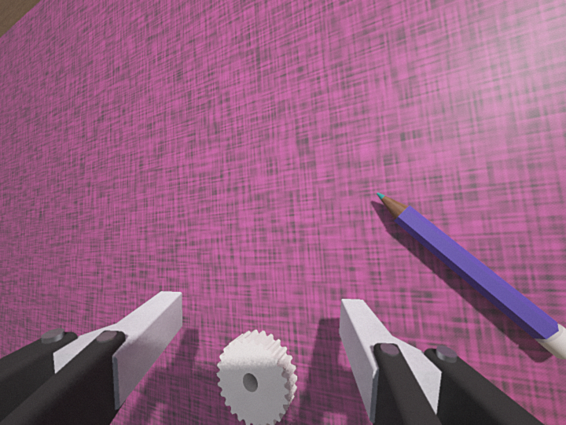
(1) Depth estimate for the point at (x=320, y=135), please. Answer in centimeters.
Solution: Around 13.1 centimetres.
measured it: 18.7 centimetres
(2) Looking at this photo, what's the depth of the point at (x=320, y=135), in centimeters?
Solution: You said it's 18.7 centimetres.
